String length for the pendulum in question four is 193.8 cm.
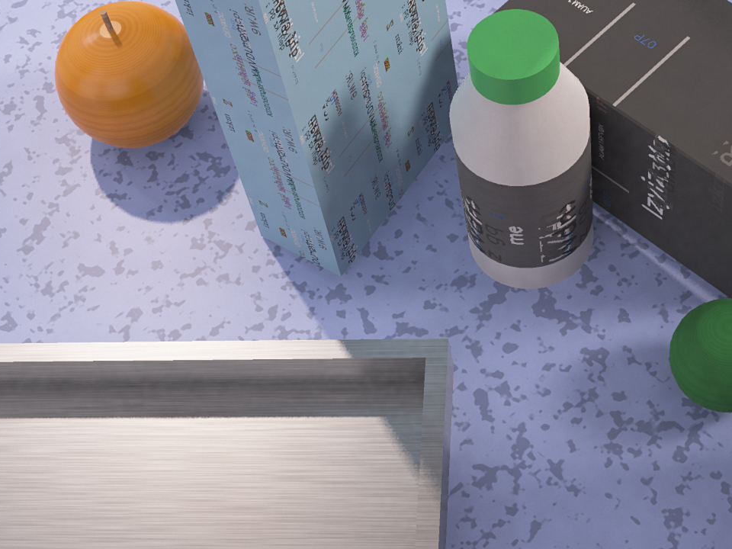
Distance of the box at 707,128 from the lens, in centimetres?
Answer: 51.9 cm
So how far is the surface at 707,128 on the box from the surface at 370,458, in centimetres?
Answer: 16.6 cm
